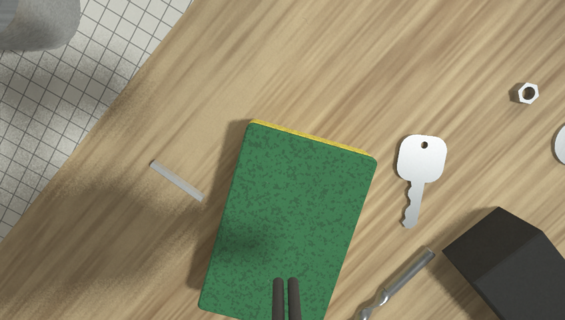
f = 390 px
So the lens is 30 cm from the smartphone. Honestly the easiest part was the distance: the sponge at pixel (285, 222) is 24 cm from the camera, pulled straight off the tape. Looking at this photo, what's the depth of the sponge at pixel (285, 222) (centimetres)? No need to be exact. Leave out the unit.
24
